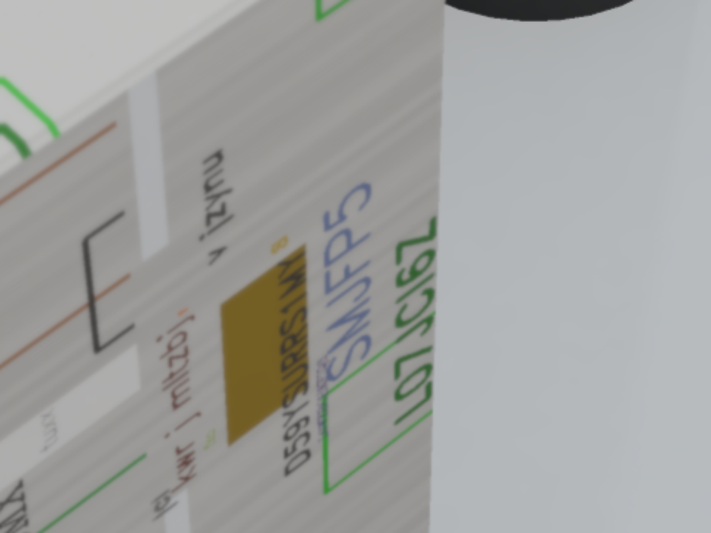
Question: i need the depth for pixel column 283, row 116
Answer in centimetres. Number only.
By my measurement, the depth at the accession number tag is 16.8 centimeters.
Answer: 26.2

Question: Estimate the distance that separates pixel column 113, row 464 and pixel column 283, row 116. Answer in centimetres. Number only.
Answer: 3.5

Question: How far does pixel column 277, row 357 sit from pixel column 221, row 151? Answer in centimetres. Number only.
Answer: 3.3

